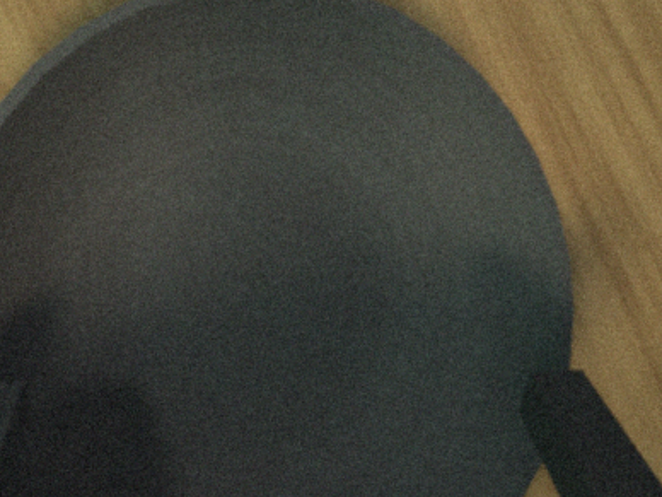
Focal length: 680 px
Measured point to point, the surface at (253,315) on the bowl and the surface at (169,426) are 1.4 in apart.
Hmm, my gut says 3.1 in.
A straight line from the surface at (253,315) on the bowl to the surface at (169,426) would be 1.4 in long.
